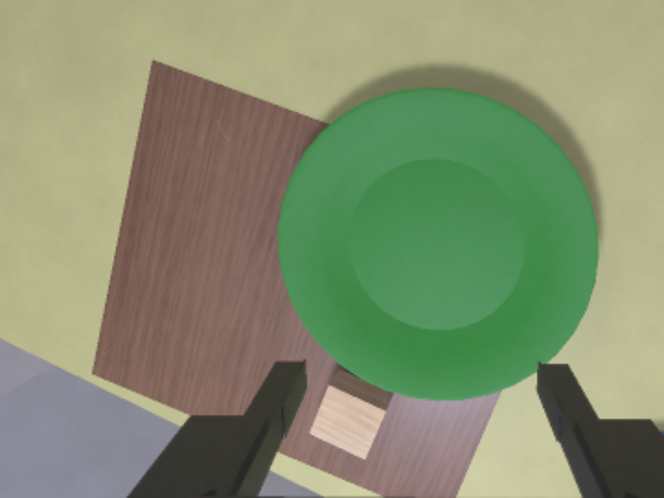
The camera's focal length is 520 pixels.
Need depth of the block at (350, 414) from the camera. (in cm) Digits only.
43.3
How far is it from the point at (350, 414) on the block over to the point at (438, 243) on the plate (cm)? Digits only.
15.7
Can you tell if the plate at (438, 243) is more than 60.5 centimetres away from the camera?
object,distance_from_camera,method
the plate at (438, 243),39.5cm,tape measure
no
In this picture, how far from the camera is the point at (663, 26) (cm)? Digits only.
30.9
